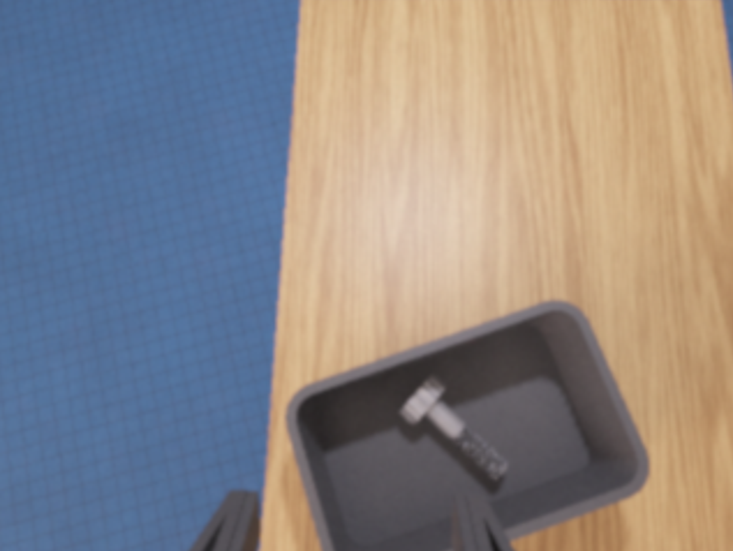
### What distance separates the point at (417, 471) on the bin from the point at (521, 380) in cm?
10.4 centimeters

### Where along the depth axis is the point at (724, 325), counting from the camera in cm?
43.8 centimeters

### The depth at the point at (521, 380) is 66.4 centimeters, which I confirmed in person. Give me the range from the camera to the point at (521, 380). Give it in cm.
66.4 centimeters

